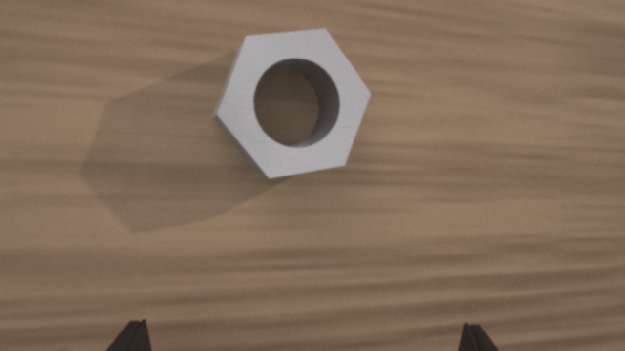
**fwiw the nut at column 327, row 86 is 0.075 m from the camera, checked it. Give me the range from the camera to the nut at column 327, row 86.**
0.075 m

